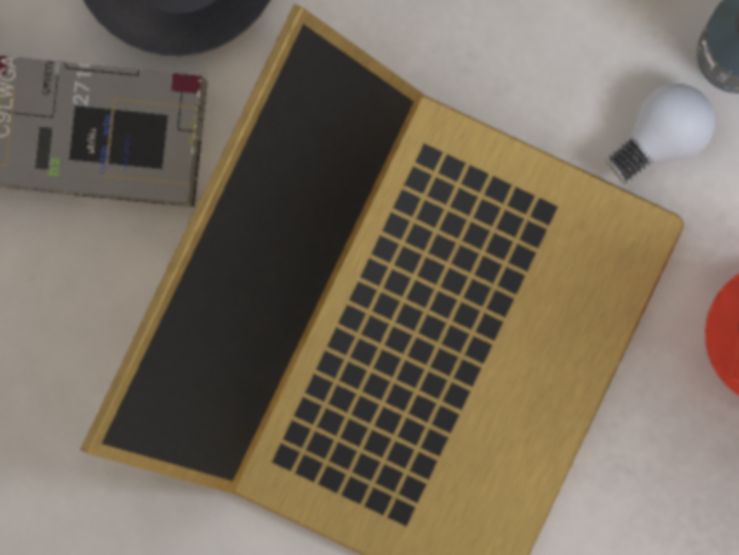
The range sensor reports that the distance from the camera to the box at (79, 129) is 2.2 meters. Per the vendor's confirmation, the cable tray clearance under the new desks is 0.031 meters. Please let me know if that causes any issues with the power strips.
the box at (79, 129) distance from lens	2.2 meters
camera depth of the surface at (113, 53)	2.2 meters
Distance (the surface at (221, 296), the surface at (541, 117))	0.4 meters
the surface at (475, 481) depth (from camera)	2.2 meters
